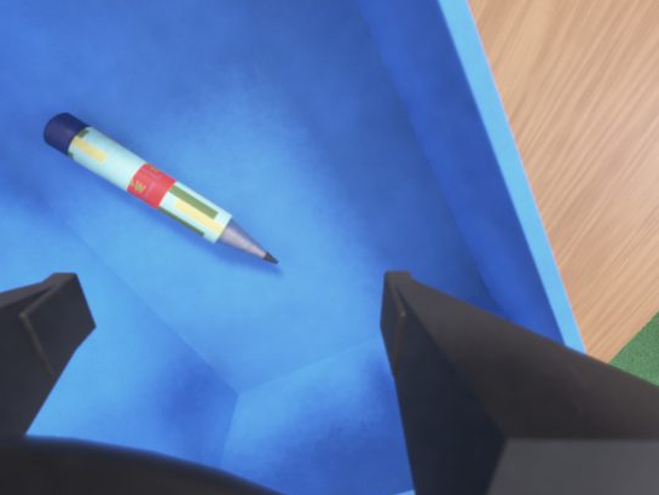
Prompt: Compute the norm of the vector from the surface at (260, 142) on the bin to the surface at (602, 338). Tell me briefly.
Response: ~203 millimeters

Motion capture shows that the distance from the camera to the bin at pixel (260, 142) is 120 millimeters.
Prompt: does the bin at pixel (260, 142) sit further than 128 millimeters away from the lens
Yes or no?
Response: No.

